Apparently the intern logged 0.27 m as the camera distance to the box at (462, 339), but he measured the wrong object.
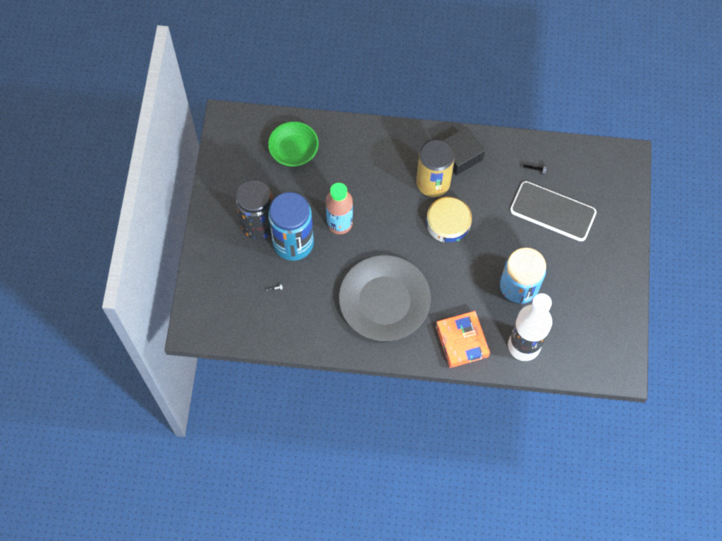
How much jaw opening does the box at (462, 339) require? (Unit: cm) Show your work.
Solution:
Depth ≈ 219.1 cm
Edges: (443, 345), (482, 332)
Size in pixels = √((482 − 443)² + (345 − 332)²) = 41 px
Focal length ≈ 1200 px
Real size = depth × size in pixels / focal length = 219.1 × 41 / 1200 = 7.5 cm
